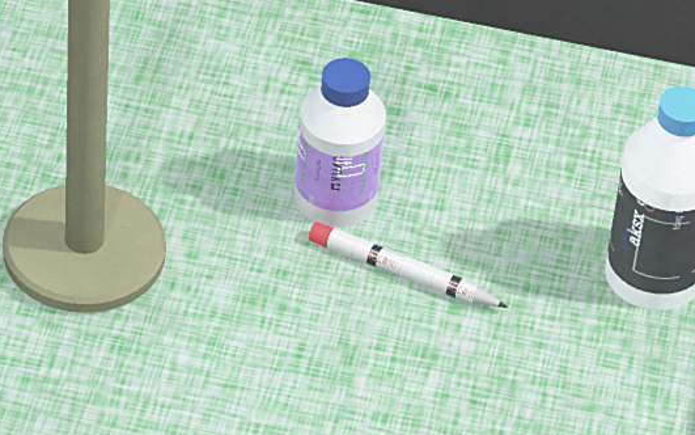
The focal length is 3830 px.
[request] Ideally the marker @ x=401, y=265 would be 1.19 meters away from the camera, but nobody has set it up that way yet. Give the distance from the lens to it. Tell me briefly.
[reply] The marker @ x=401, y=265 is at a depth of 2.38 meters.
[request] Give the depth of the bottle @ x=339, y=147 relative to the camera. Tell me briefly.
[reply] The camera depth at the bottle @ x=339, y=147 is 2.36 meters.
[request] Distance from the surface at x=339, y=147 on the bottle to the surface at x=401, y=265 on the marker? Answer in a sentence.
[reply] The direct distance between the surface at x=401, y=265 on the marker and the surface at x=339, y=147 on the bottle works out to 0.08 meters.
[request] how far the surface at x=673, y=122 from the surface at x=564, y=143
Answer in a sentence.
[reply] The surface at x=673, y=122 and the surface at x=564, y=143 are 0.2 meters apart.
